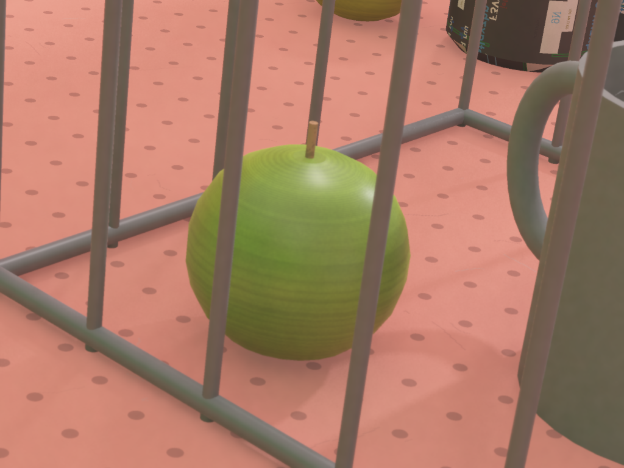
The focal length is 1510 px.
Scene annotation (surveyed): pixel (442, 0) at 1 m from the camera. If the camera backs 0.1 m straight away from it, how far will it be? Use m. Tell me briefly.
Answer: That comes to 1.1 m.
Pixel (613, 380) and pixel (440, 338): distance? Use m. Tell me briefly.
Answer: Taking depth into account, pixel (613, 380) and pixel (440, 338) are 0.091 m apart.
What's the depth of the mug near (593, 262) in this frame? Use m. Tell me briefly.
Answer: The distance between the lens and the mug near (593, 262) is 0.497 m.
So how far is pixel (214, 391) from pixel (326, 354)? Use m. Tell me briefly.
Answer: The vector from pixel (214, 391) to pixel (326, 354) has a length of 0.049 m.
